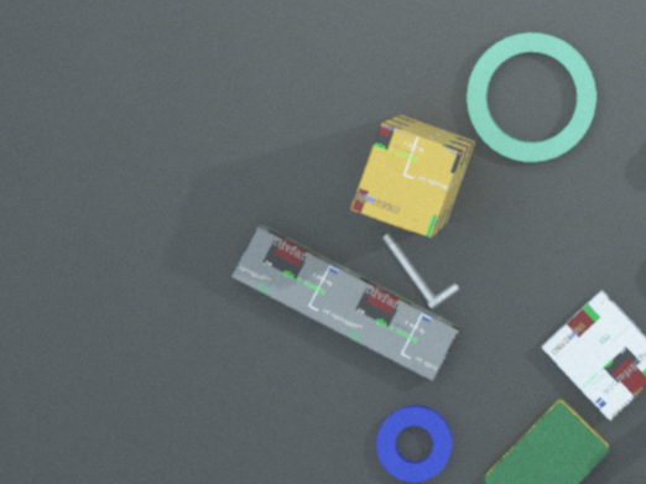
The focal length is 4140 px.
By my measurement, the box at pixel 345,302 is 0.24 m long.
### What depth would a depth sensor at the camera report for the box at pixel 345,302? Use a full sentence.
The depth of the box at pixel 345,302 is 4.41 m.

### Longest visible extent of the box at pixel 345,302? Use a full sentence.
The longest visible dimension of the box at pixel 345,302 is 0.24 m.

